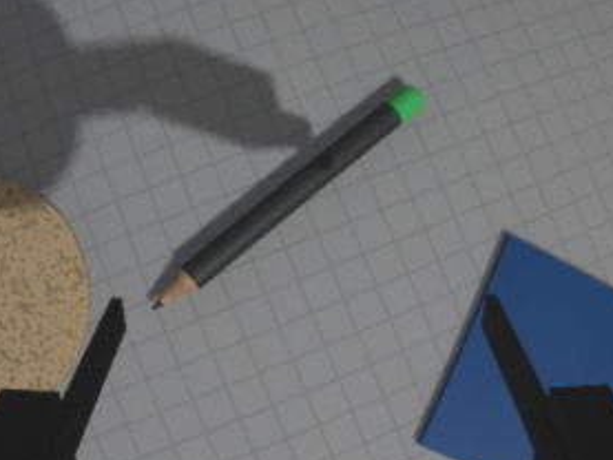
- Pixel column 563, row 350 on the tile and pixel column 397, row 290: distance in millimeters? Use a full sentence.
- The straight-line distance between pixel column 563, row 350 on the tile and pixel column 397, row 290 is 75mm.
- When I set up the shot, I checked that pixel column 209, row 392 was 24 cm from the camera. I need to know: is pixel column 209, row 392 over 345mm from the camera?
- no
